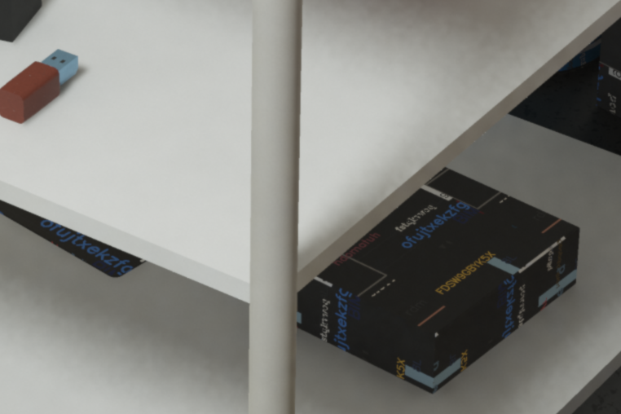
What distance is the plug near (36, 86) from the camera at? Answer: 1.169 meters, roughly.
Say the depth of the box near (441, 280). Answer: About 1.334 meters.
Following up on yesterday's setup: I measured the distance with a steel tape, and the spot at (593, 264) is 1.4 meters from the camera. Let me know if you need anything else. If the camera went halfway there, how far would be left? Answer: That would be 0.7 meters.
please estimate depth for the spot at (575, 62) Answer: Depth: 1.518 meters.
